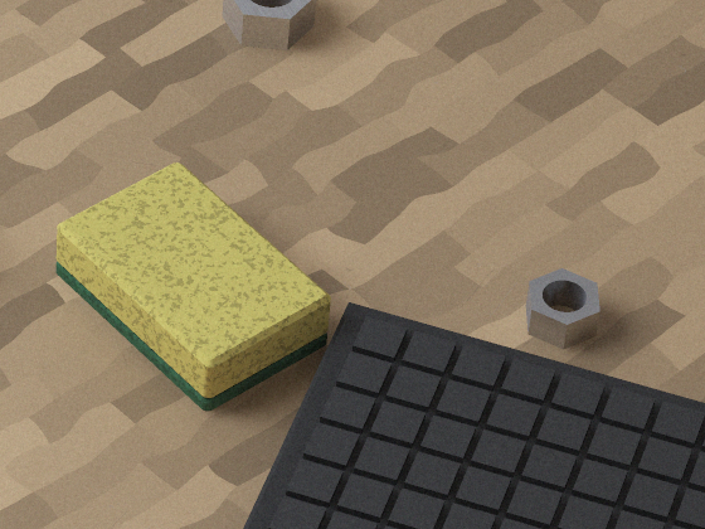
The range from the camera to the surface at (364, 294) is 1.6 m.
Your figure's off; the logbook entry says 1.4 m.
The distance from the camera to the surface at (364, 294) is 1.4 m.
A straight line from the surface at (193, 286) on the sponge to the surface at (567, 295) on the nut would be 0.13 m long.
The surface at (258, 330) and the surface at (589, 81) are 0.19 m apart.
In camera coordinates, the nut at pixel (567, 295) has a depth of 1.4 m.
